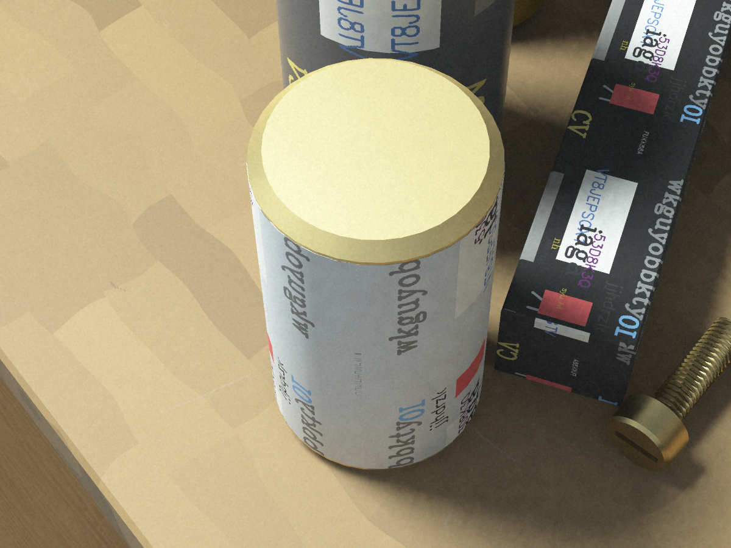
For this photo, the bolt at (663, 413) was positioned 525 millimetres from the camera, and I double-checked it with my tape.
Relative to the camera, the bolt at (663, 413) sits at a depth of 525 millimetres.
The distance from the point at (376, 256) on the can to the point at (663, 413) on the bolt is 147 millimetres.
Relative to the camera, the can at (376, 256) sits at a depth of 429 millimetres.
